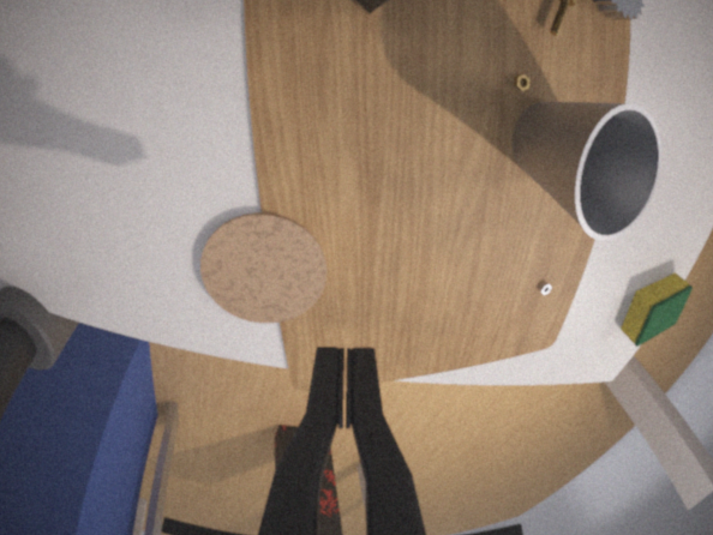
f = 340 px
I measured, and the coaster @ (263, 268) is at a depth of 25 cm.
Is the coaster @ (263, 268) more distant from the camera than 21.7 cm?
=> Yep
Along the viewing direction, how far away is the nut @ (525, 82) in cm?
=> About 20.3 cm
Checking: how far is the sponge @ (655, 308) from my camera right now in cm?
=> About 33 cm
